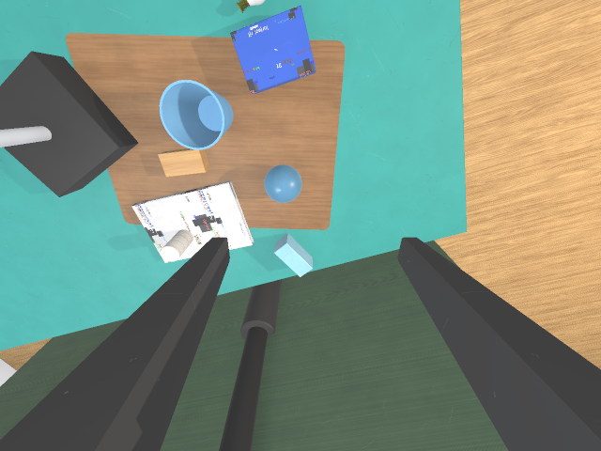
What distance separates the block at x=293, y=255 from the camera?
49 centimeters
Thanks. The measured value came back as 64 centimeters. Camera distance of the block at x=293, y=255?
64 centimeters
